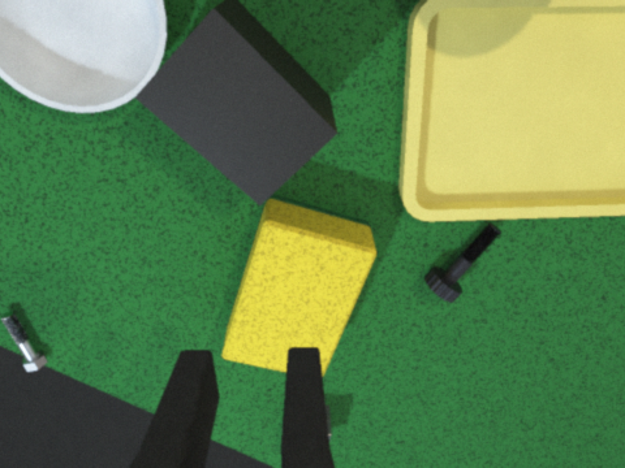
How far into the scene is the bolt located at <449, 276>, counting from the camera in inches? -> 12.5
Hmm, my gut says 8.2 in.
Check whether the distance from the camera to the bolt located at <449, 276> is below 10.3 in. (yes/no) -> no
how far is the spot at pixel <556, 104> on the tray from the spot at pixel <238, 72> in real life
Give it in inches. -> 7
